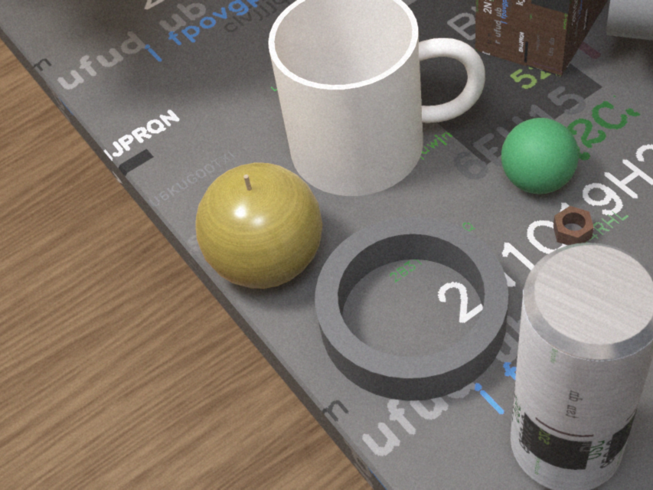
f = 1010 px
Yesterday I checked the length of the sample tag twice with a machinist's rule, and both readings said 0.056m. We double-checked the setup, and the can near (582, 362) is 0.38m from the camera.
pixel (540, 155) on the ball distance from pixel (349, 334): 0.147m
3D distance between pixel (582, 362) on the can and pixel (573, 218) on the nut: 0.204m
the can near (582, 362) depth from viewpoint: 0.38m
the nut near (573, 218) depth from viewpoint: 0.57m
